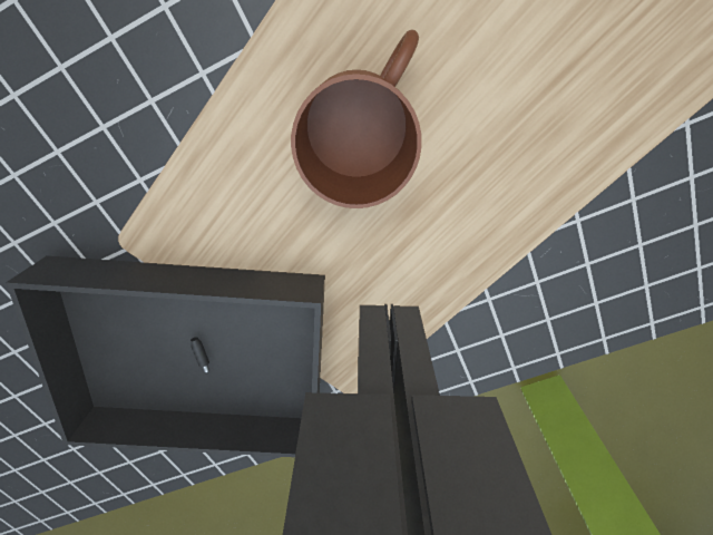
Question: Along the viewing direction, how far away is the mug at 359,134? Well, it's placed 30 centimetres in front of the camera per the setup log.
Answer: 30 centimetres

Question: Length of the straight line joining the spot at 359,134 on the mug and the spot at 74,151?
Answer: 21 centimetres

